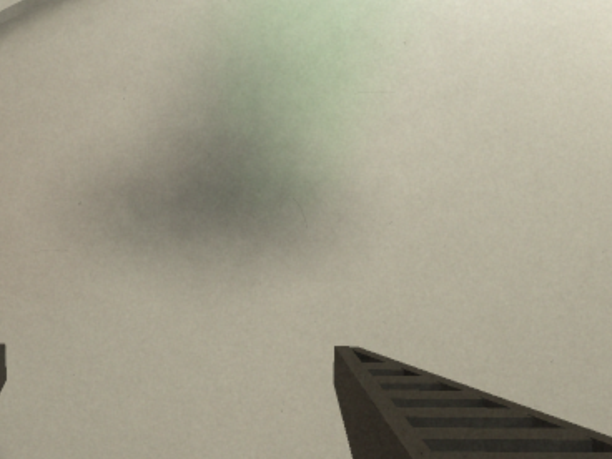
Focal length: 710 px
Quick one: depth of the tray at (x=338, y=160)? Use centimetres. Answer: 23 centimeters
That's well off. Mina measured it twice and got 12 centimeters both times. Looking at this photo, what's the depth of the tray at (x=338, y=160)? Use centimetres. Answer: 12 centimeters
